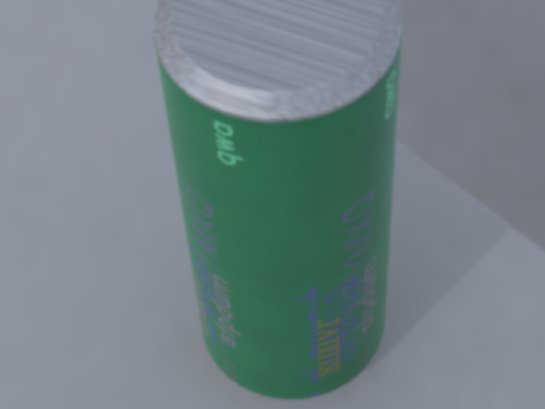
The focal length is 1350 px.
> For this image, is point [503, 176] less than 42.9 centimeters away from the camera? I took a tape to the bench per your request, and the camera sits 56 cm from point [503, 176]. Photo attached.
no
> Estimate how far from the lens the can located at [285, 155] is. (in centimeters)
22.9 centimeters
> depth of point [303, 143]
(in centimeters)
22.6 centimeters
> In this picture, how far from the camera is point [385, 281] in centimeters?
29.2 centimeters
